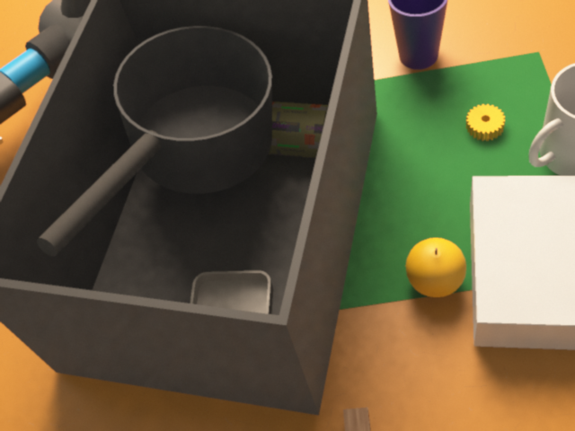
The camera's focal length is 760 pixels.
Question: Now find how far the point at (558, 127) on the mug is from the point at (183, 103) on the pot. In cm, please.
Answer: Approximately 43.2 centimeters

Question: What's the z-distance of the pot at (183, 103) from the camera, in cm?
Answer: Approximately 92.3 centimeters

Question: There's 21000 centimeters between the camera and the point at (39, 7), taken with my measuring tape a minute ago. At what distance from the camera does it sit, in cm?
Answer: 21000 centimeters can't be right. It looks like about 119.8 centimeters.

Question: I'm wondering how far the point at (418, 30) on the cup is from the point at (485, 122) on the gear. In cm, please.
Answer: Approximately 14.1 centimeters

